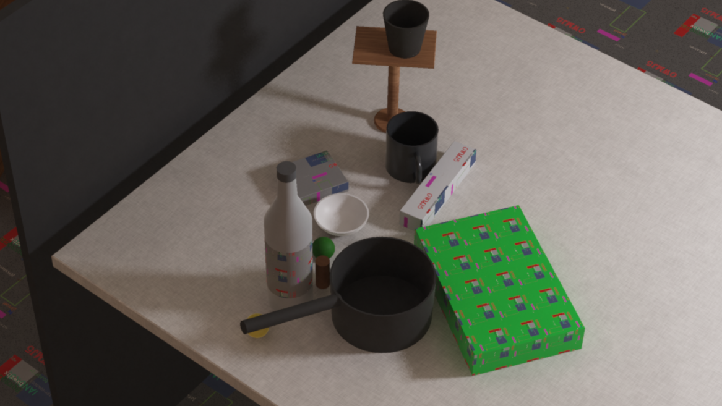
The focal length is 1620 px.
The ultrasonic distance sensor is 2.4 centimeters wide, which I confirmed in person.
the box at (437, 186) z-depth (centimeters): 281
